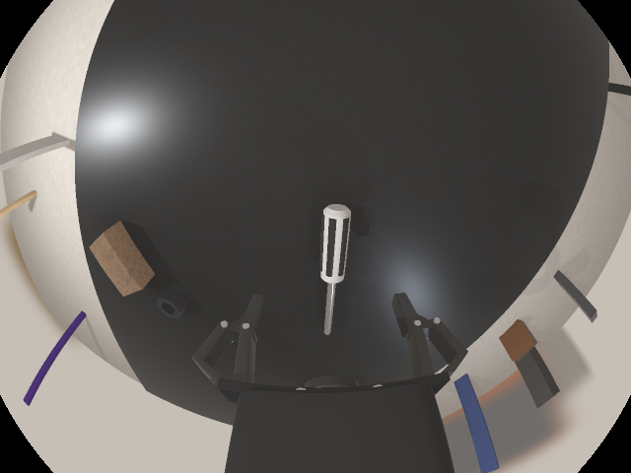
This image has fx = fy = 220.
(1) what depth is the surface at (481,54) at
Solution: about 9.6 cm
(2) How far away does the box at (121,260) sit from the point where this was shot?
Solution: about 16.1 cm
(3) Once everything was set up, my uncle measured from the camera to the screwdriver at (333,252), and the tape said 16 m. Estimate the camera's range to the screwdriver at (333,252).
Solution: I think there's been a mix-up: it looks like 15.9 cm, not 16 m.
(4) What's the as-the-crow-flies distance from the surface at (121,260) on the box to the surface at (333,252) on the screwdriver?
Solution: about 21 cm
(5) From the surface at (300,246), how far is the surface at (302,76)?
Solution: about 13.1 cm
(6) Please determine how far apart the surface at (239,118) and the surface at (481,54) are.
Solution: about 20.2 cm
